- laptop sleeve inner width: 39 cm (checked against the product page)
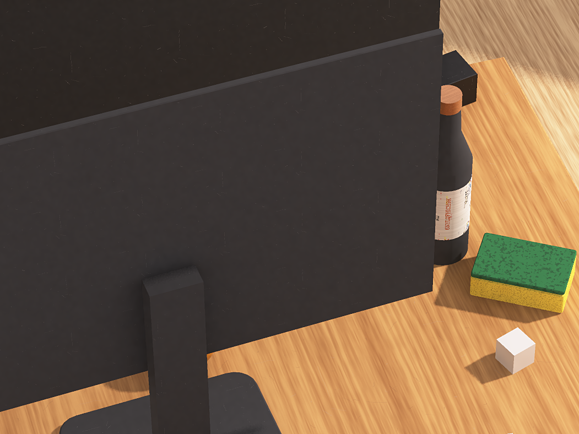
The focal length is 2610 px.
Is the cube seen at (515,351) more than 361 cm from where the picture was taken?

No.

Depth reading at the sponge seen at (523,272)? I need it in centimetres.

287

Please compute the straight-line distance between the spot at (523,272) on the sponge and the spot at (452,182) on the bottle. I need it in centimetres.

13

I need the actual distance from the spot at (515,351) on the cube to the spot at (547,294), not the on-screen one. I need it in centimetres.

10

